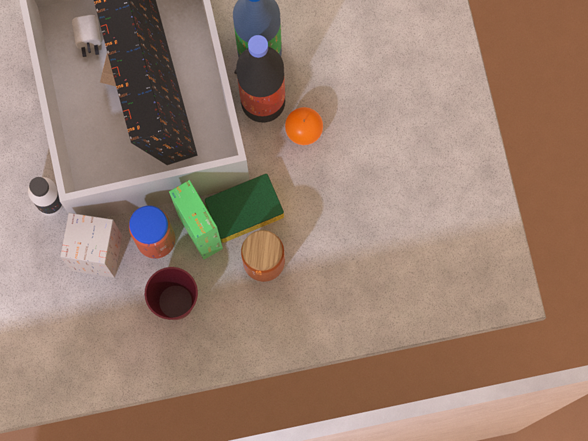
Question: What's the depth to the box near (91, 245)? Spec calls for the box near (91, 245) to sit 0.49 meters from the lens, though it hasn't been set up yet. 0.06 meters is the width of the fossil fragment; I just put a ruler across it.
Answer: About 2.43 meters

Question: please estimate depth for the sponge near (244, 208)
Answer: About 2.53 meters

